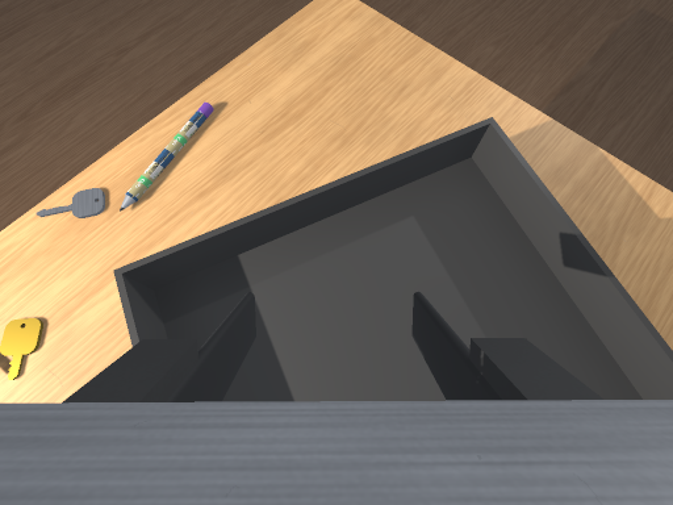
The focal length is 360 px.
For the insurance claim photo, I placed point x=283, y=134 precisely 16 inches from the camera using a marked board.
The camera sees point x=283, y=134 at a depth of 16 inches.
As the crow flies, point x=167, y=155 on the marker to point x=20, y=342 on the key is 8.7 inches.
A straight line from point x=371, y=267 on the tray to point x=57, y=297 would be 11.9 inches long.
